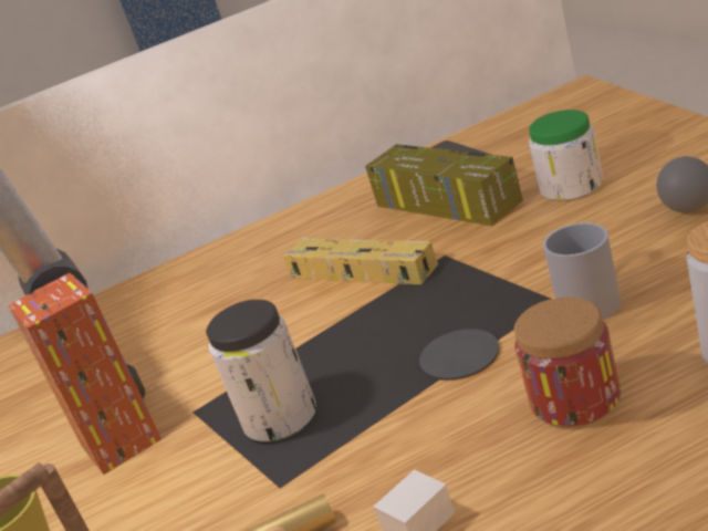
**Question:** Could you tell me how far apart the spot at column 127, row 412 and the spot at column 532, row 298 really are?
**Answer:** around 462 mm

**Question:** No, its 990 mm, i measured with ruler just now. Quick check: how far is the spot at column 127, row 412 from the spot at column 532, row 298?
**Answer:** 990 mm

